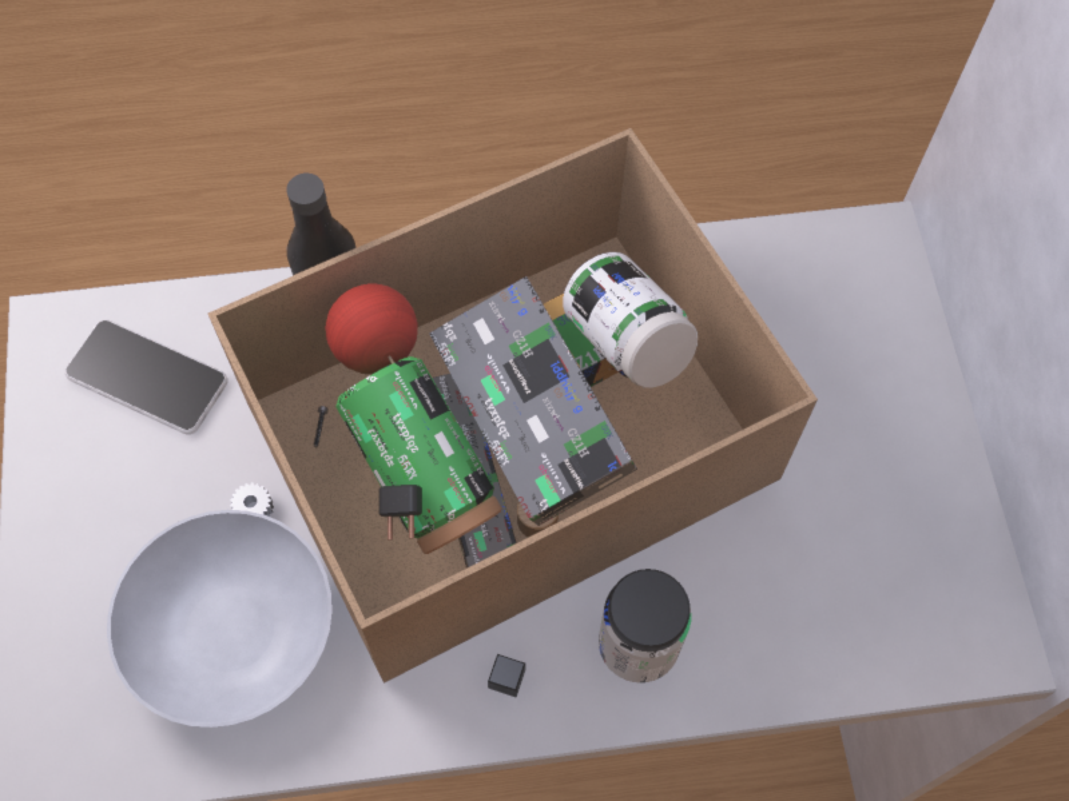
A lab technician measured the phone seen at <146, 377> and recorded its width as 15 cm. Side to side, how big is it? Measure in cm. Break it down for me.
True size ~ 15.0 cm (your figure)
Answer: 15.0 cm
